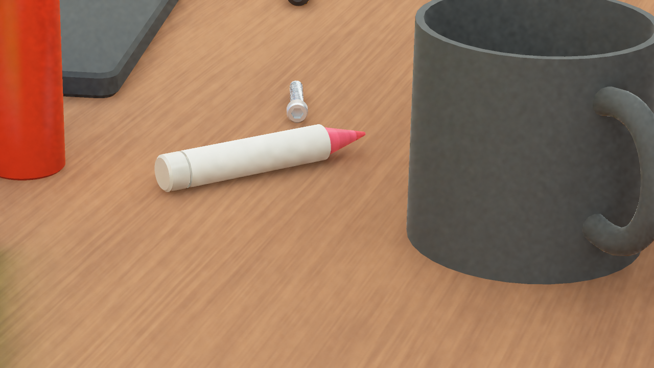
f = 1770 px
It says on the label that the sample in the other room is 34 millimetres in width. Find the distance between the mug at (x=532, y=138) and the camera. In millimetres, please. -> 601 millimetres
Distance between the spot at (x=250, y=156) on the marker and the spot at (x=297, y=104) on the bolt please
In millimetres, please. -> 70 millimetres
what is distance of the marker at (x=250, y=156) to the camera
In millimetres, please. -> 702 millimetres
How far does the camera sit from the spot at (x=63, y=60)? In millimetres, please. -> 804 millimetres
